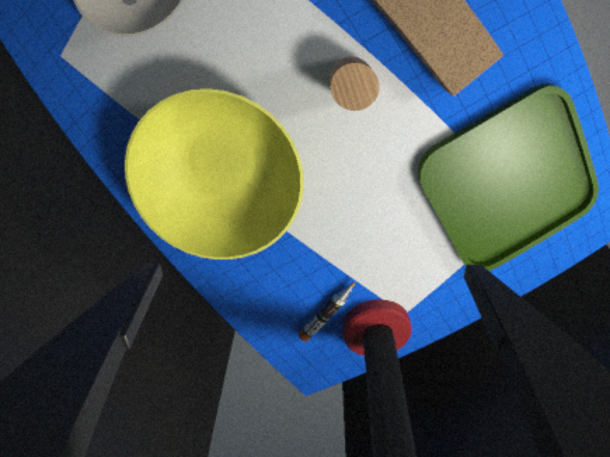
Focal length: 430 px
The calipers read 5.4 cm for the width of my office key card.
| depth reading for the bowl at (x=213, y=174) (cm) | 45 |
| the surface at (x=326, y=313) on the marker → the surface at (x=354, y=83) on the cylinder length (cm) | 29 |
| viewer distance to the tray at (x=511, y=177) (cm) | 44 |
